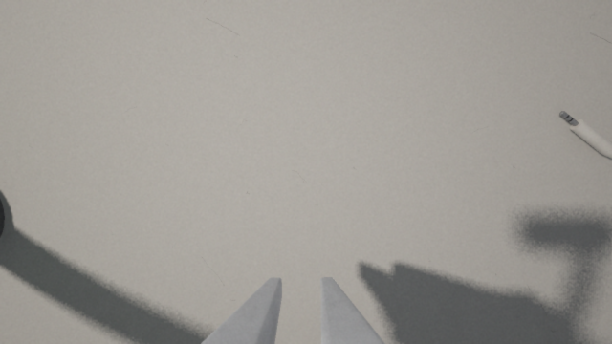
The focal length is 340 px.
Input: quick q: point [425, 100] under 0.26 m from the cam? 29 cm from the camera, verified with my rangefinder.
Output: Nope
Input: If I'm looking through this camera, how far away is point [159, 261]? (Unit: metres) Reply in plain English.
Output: Point [159, 261] sits 0.343 m from the camera.
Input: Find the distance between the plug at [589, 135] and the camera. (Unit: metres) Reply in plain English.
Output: The range from the camera to the plug at [589, 135] is 0.276 m.
